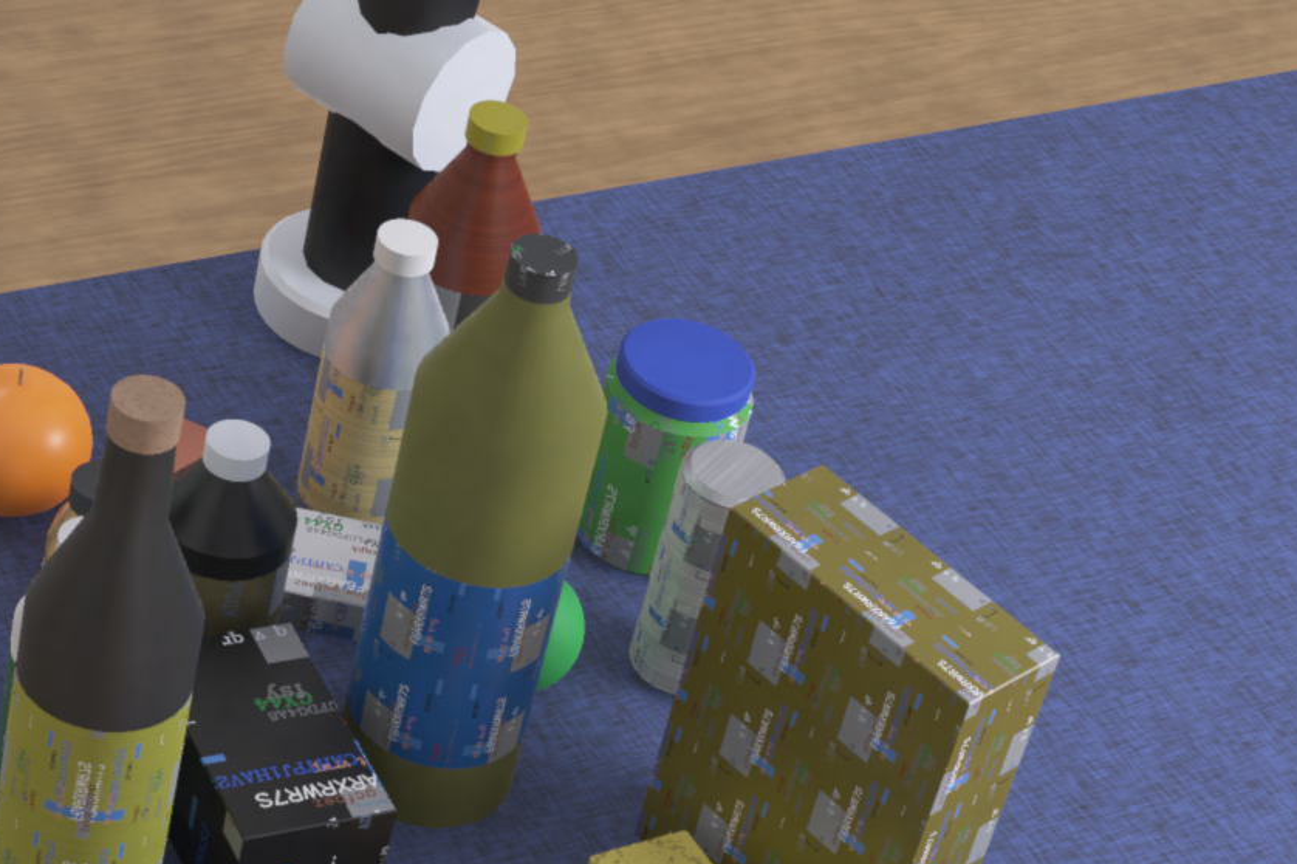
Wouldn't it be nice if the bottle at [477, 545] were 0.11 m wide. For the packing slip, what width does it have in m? 0.09 m
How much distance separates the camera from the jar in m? 1.9 m
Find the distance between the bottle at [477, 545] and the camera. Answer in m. 1.67 m
